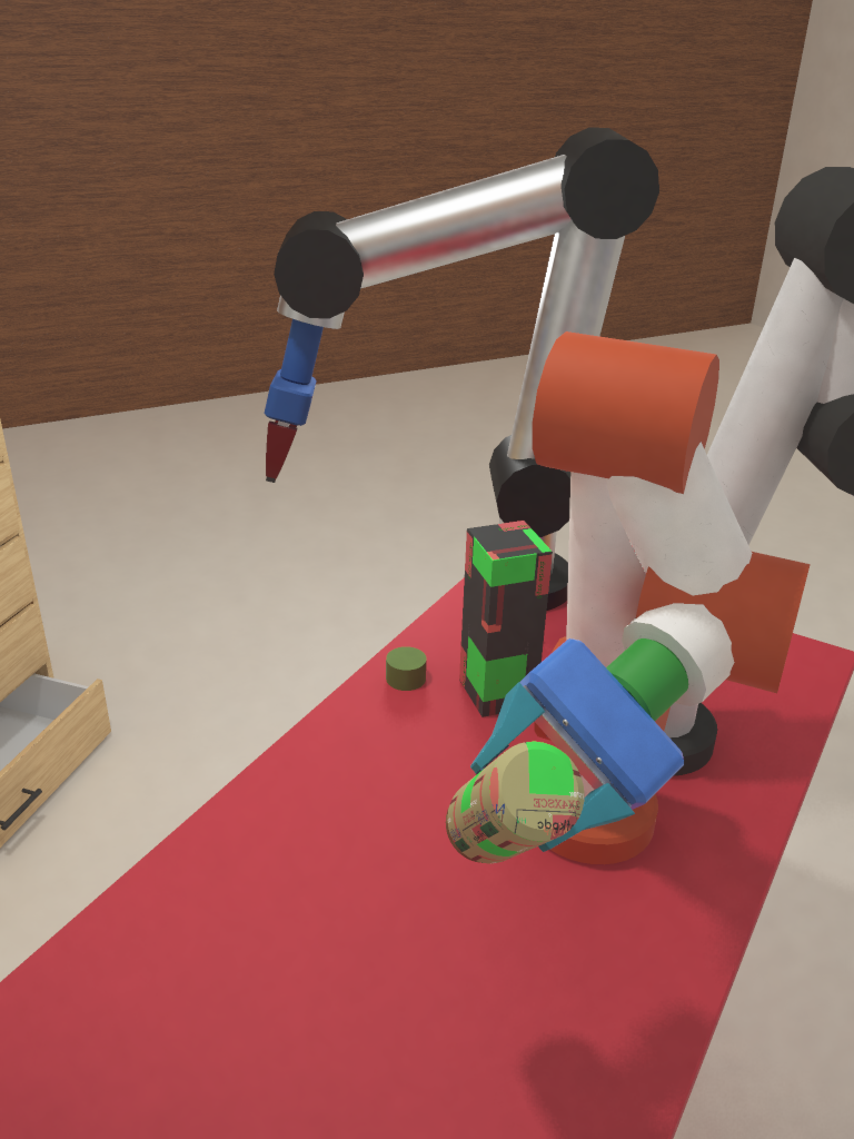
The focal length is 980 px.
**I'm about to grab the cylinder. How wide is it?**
4.7 cm, roughly.

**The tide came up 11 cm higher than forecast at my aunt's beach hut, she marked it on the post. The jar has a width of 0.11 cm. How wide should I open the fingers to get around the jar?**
It looks closer to 5.9 cm, so I'd double-check that 0.11 cm.

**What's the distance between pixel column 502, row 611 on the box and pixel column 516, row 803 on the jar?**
Just about 50.3 cm.

